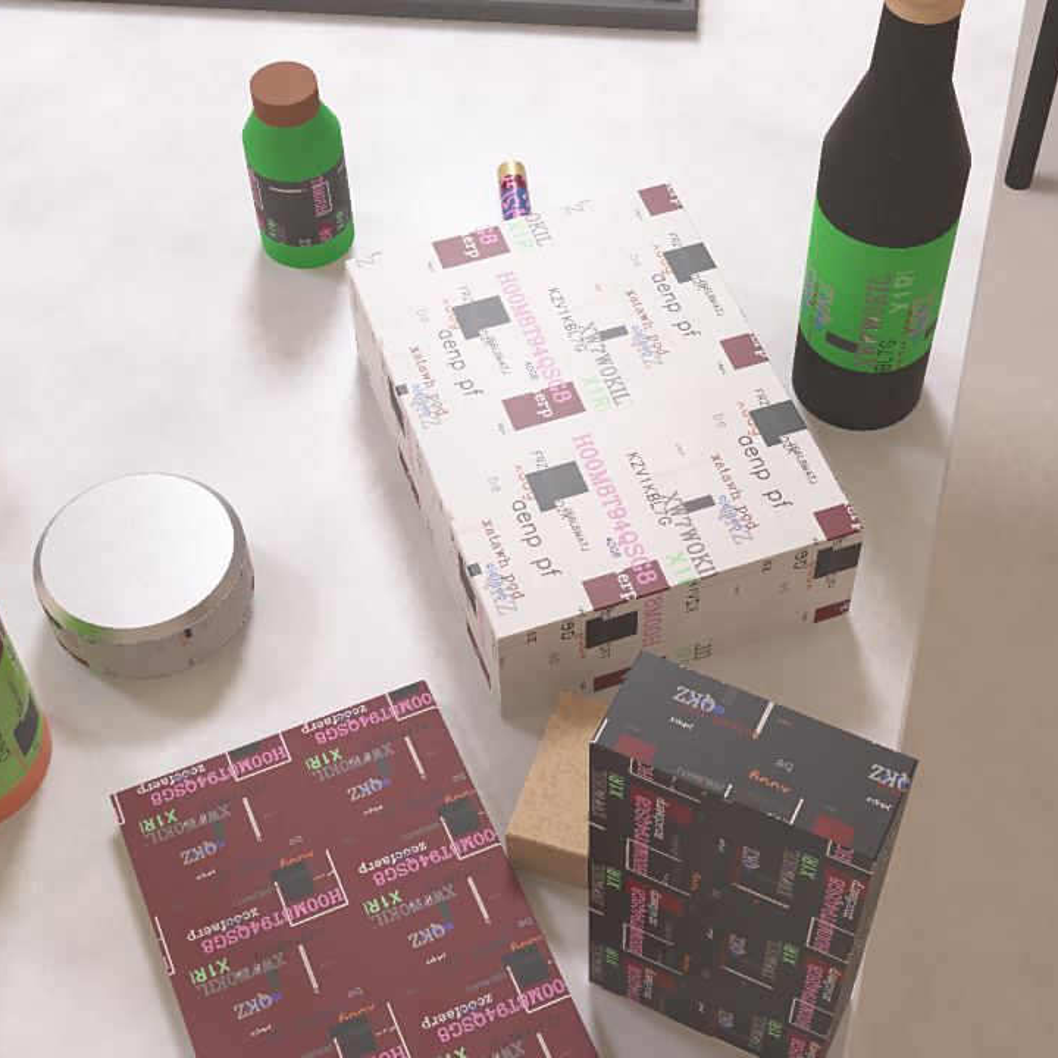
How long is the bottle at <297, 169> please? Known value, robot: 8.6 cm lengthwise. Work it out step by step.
Actual size = 8.6 cm (as stated)
Answer: 8.6 cm
